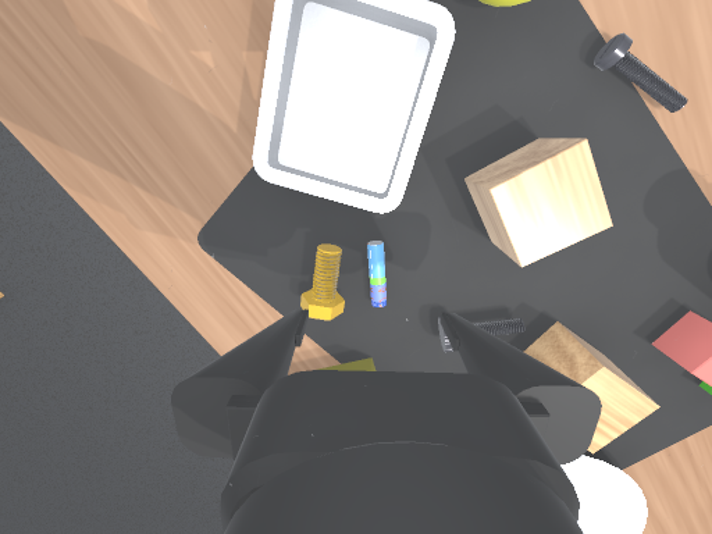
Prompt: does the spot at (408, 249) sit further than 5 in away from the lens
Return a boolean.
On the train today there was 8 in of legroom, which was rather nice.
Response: true

